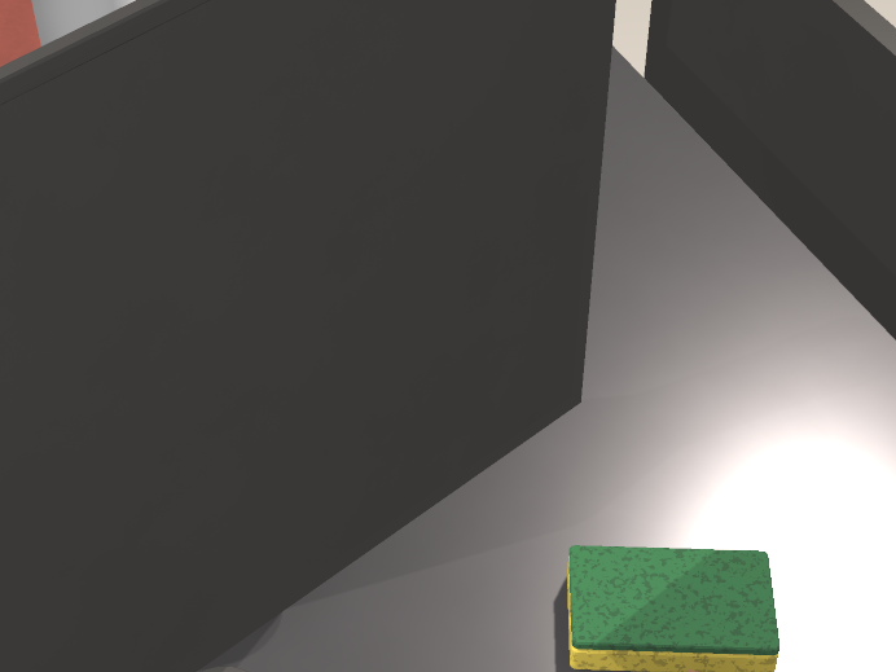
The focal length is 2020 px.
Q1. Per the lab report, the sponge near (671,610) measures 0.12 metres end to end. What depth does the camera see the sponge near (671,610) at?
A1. roughly 1.186 metres

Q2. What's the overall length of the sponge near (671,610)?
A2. 0.12 metres

